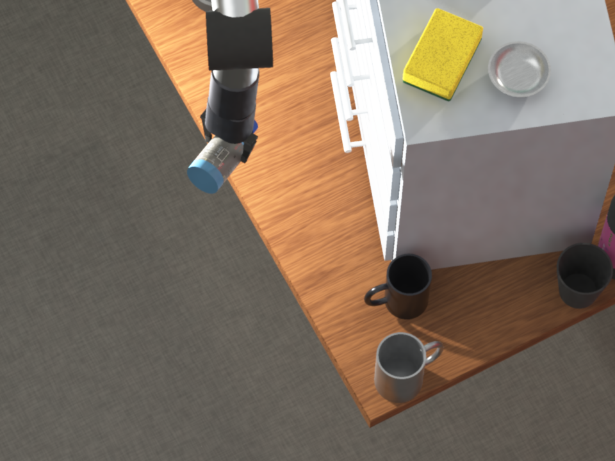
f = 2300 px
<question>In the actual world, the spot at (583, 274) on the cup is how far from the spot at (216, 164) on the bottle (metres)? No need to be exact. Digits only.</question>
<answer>0.7</answer>
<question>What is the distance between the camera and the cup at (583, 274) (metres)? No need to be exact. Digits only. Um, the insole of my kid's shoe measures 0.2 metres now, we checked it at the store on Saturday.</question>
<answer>3.6</answer>
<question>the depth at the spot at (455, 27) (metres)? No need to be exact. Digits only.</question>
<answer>3.2</answer>
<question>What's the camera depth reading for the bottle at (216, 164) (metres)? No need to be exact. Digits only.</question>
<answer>3.2</answer>
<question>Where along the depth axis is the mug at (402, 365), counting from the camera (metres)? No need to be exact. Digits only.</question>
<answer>3.5</answer>
